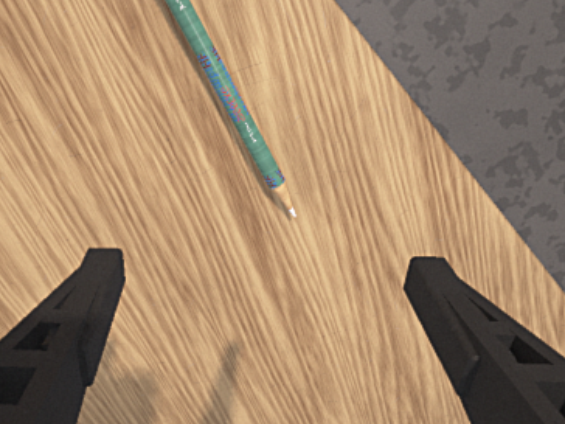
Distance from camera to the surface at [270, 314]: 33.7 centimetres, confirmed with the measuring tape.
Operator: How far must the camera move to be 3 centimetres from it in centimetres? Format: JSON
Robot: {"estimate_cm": 30.7}
